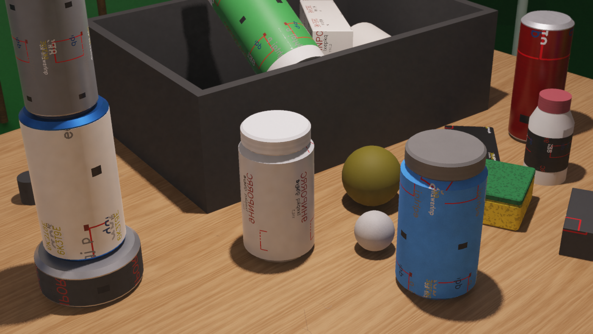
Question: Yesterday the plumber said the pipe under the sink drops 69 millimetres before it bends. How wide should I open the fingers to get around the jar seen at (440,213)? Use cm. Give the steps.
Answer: Distance ≈ 63.7 cm
Opposite edges: (398, 212), (483, 216)
Size in the image = √((483 - 398)² + (216 - 212)²) = 85 px
Focal length ≈ 830 px
Real size = distance · size in the image / focal length = 63.7 · 85 / 830 = 6.5 cm
